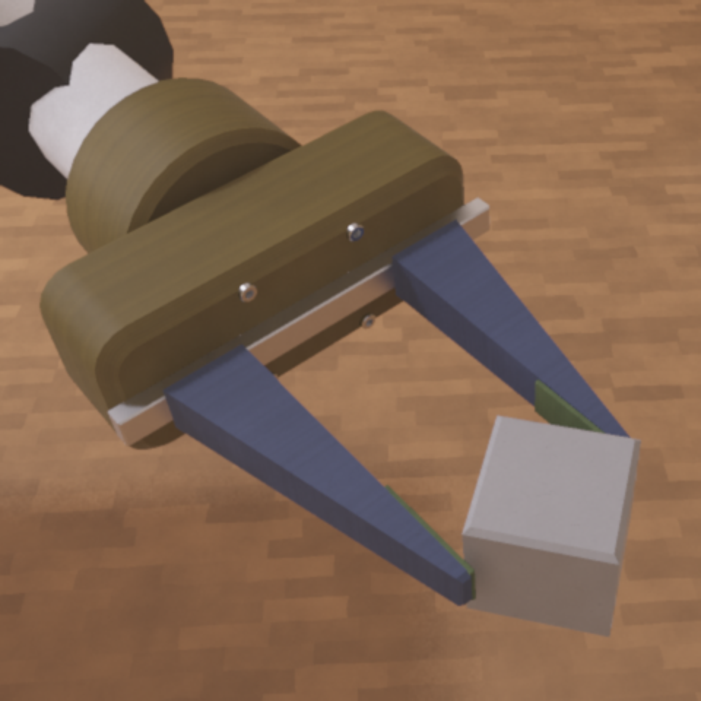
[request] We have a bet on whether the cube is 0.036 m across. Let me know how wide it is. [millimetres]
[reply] 33 mm.
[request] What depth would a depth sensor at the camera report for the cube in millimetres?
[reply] 227 mm.
